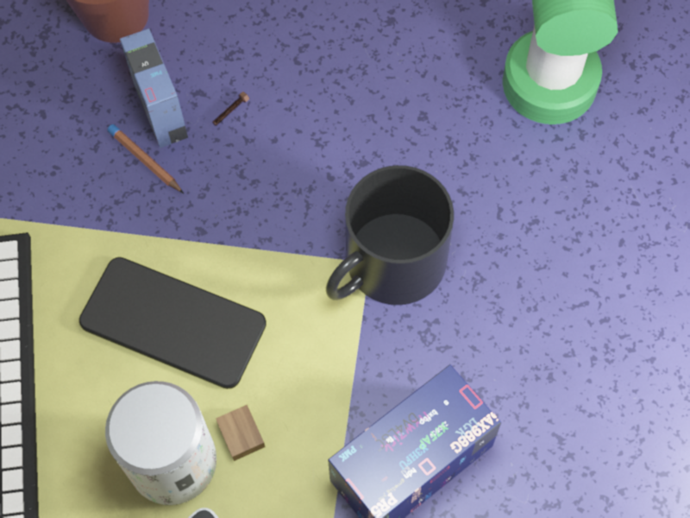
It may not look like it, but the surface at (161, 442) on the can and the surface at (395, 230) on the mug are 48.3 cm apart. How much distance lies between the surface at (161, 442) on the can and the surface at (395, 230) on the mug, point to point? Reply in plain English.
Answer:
Straight-line distance, the surface at (161, 442) on the can to the surface at (395, 230) on the mug: 48.3 cm.
